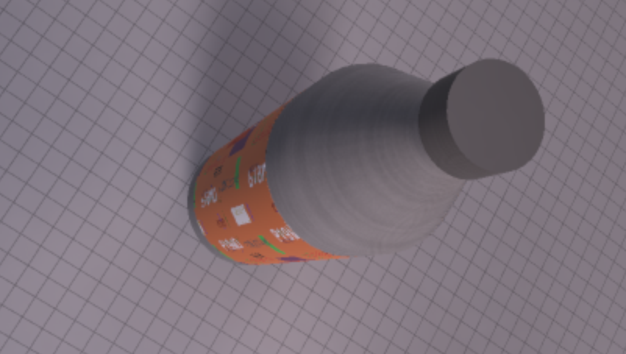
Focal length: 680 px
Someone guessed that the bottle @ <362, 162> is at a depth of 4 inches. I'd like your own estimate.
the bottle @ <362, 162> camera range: 8.3 inches
